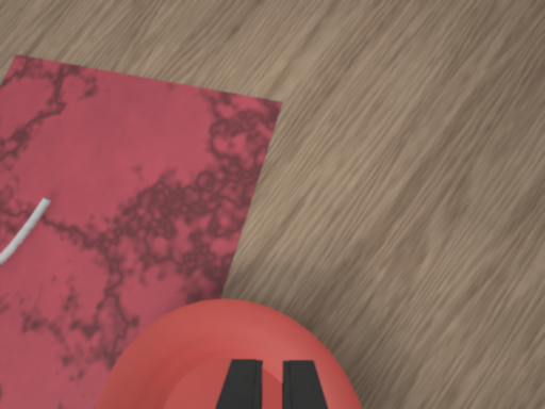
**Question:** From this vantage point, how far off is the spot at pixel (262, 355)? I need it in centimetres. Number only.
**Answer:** 18.3

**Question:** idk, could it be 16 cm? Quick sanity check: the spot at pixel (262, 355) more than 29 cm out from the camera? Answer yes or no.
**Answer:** no

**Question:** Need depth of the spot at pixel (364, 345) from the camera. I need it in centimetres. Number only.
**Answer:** 18.3

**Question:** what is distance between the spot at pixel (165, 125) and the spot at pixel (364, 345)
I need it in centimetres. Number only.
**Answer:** 18.6

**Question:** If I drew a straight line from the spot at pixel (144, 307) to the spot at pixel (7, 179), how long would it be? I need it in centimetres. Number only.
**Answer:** 14.7

